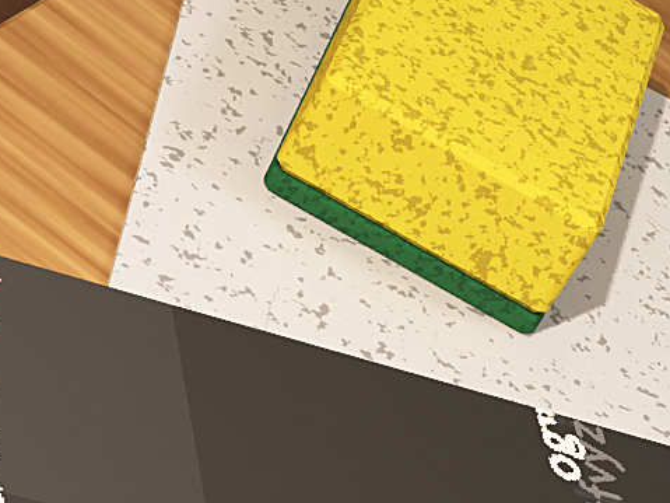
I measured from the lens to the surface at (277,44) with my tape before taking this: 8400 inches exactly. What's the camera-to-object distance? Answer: Roughly 35.8 inches. The 8400 inches figure must have the wrong number or unit.
